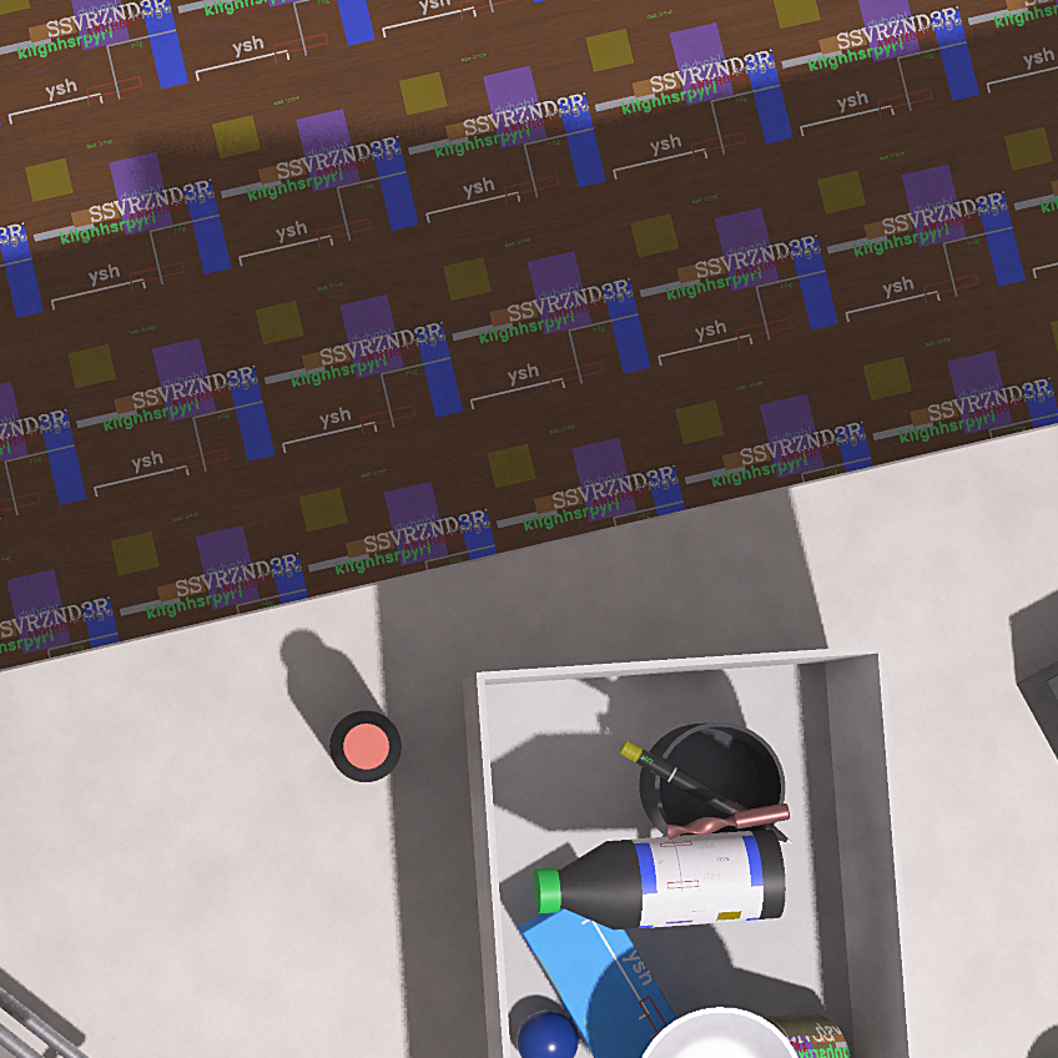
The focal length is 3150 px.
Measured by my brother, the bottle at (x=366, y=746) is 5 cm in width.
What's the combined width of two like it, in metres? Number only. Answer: 0.1
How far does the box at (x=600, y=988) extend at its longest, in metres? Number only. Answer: 0.12
